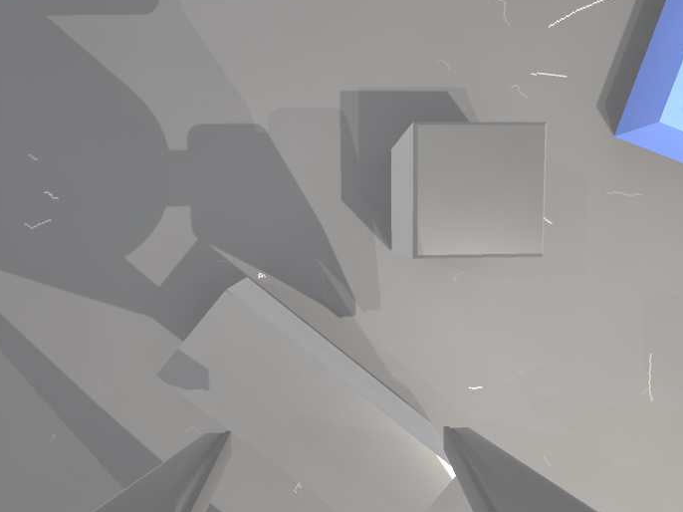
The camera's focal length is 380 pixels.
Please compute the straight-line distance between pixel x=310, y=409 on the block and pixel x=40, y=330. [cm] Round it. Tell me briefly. Estimated: 11 cm.
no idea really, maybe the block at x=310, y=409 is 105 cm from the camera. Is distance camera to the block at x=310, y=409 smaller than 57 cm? Yes
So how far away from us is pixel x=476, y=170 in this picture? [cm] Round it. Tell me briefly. About 11 cm from the camera.
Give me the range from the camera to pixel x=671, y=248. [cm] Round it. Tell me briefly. The depth is 15 cm.
